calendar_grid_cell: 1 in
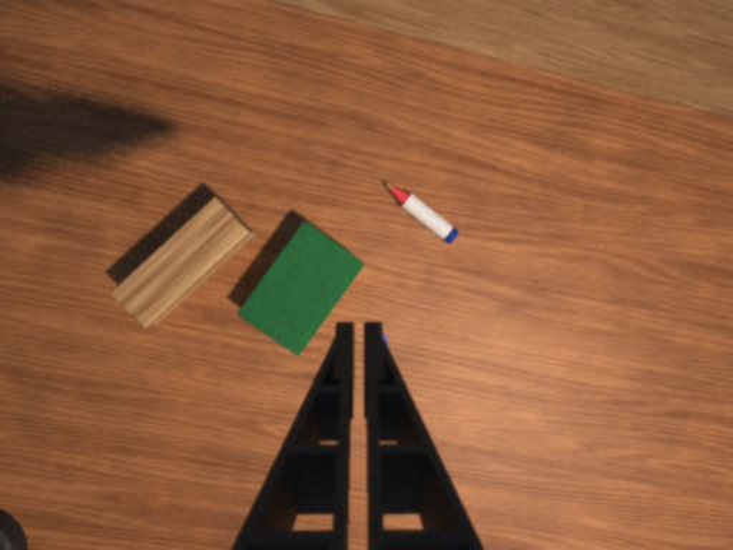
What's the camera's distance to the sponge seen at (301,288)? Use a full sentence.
Measured from the camera, the sponge seen at (301,288) is 15 in away.
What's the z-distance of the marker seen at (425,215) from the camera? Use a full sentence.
Measured from the camera, the marker seen at (425,215) is 15.9 in away.
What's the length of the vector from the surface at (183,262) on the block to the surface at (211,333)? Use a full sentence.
The straight-line distance between the surface at (183,262) on the block and the surface at (211,333) is 3.2 in.
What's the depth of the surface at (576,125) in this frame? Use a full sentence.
The z-distance from the camera to the surface at (576,125) is 16.9 in.
